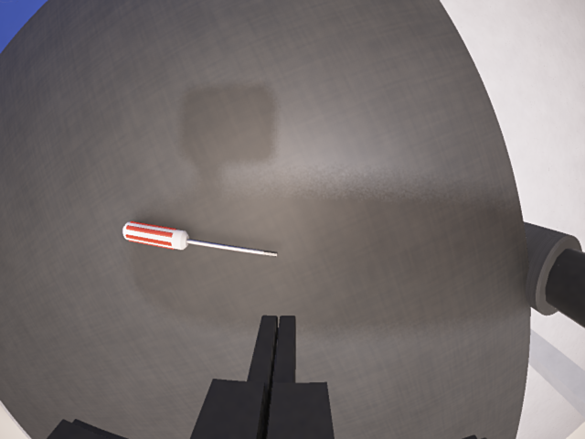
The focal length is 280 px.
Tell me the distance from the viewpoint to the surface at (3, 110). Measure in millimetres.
182 mm from the camera.

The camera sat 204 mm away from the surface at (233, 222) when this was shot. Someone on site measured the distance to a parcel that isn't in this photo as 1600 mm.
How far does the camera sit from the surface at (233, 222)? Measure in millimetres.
It's 204 mm away.

